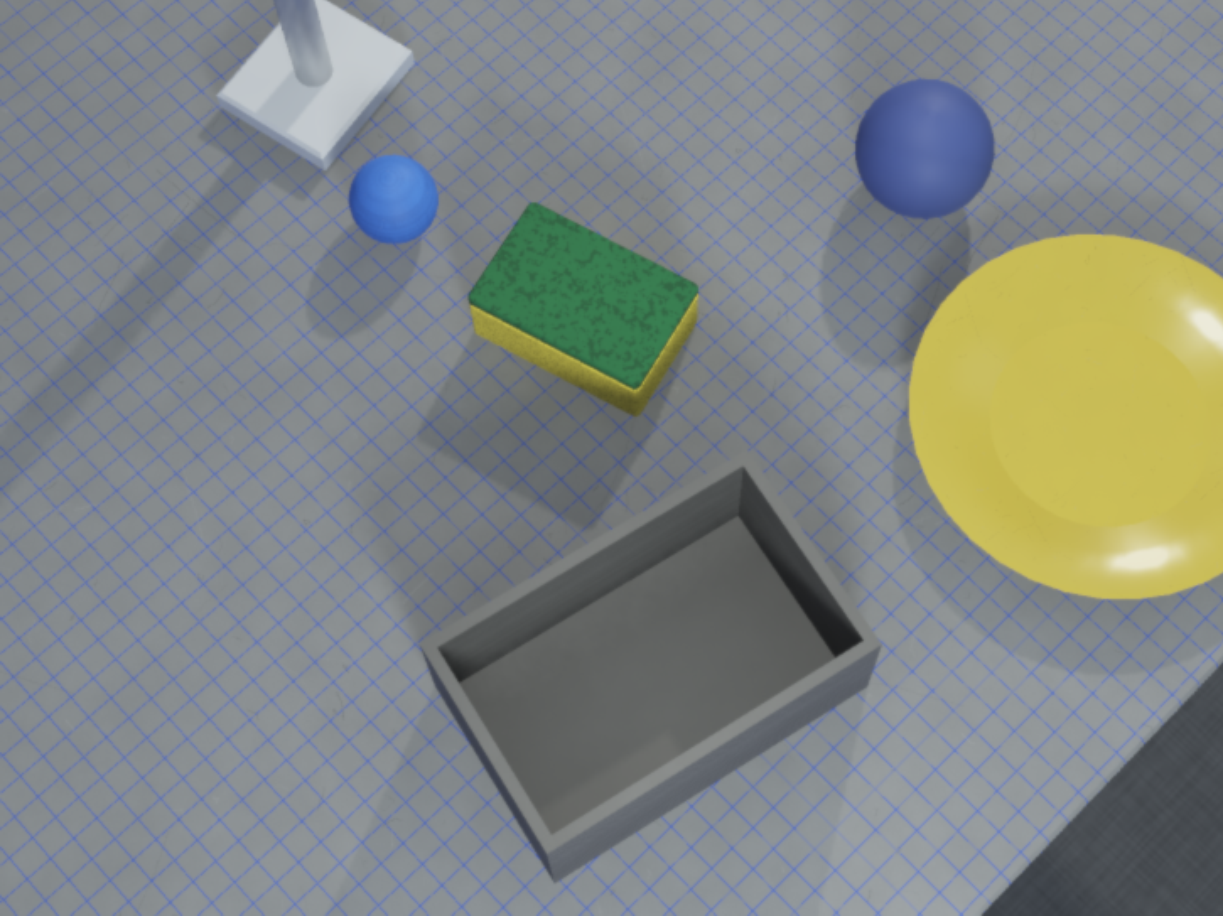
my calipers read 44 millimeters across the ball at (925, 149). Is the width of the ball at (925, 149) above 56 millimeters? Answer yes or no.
No
